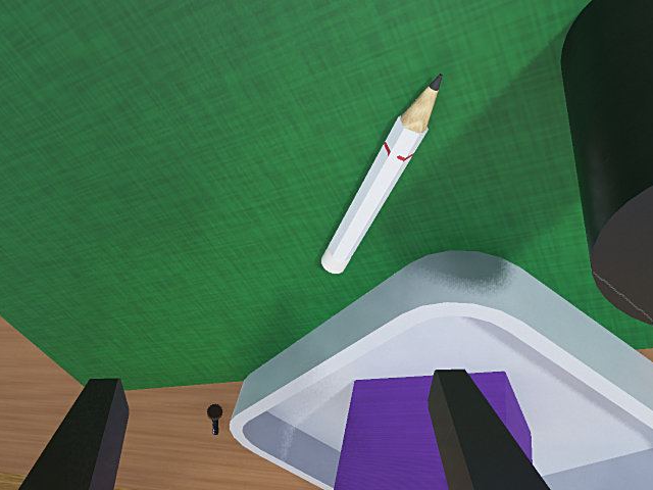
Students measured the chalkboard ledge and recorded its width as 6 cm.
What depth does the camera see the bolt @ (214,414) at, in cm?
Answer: 35 cm
